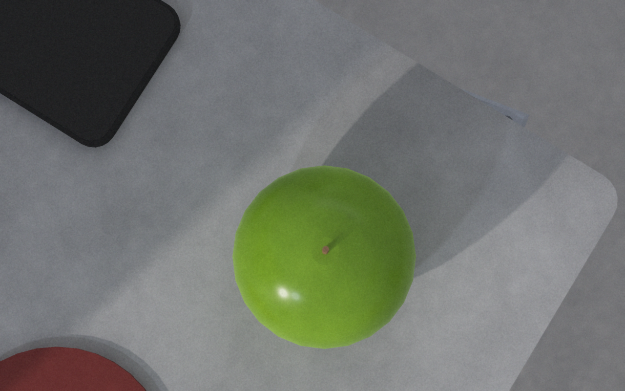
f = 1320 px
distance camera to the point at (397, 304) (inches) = 21
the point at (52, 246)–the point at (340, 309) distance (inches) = 6
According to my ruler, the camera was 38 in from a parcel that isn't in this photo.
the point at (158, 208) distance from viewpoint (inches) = 23
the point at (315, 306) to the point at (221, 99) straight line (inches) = 5
